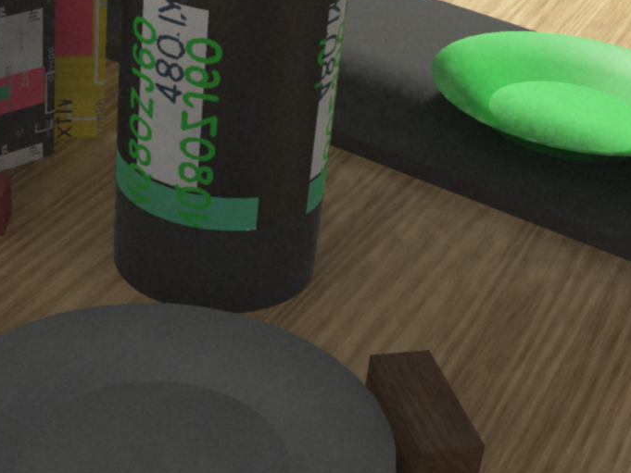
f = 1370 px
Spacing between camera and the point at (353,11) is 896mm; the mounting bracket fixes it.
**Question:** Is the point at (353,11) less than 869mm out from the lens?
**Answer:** no

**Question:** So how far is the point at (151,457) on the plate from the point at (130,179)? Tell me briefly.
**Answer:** It comes to 134mm.

